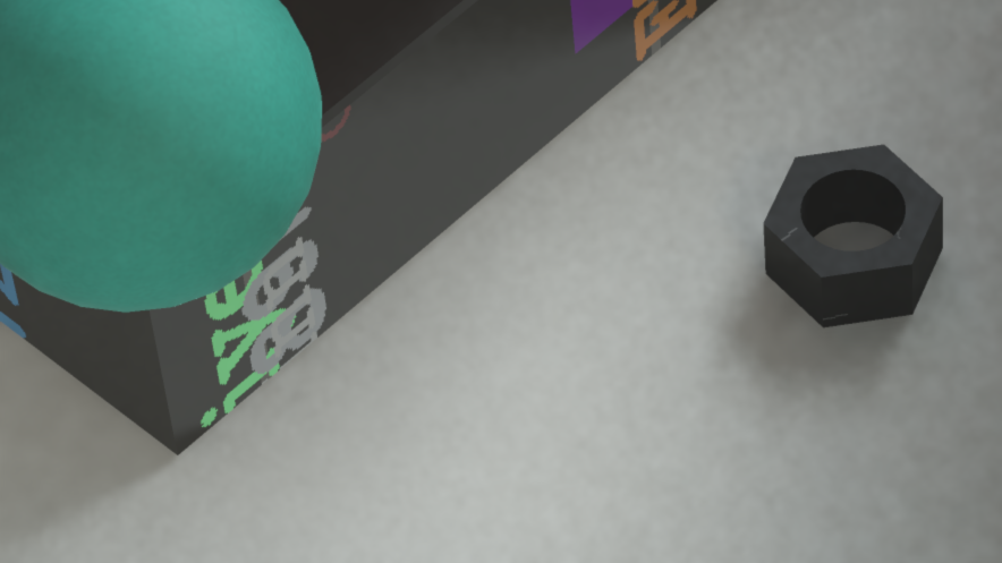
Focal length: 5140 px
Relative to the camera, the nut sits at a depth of 63.4 cm.
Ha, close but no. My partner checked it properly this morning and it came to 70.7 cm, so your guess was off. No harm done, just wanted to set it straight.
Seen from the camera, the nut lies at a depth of 70.7 cm.
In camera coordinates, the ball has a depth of 61.8 cm.
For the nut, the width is 2.4 cm.
